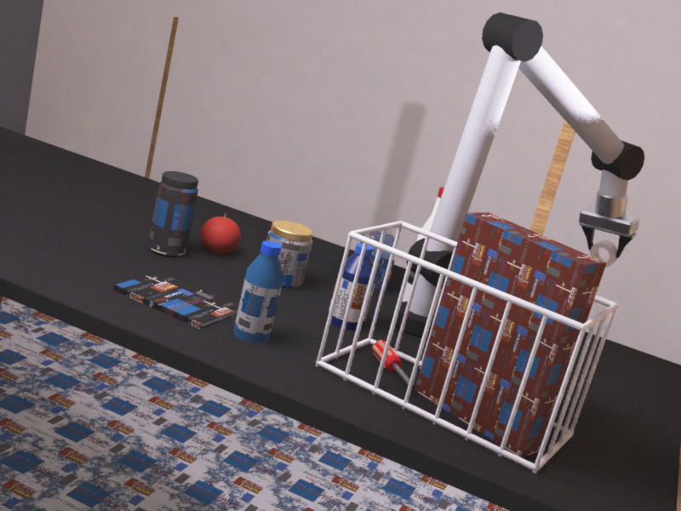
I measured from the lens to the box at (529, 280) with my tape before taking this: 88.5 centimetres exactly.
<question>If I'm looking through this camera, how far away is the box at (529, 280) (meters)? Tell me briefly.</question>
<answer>It's 0.885 m away.</answer>
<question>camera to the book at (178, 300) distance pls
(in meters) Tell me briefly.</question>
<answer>1.063 m from the camera.</answer>
